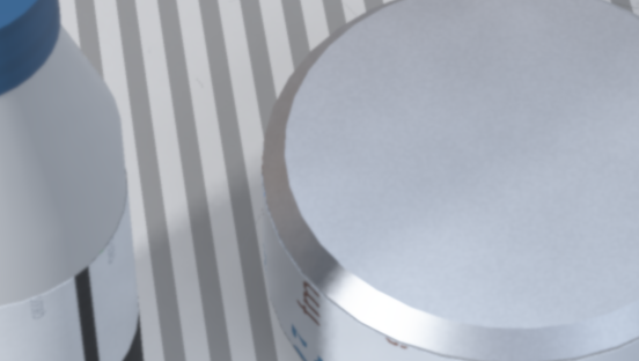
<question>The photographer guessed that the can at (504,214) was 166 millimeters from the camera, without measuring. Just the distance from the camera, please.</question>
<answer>456 millimeters.</answer>
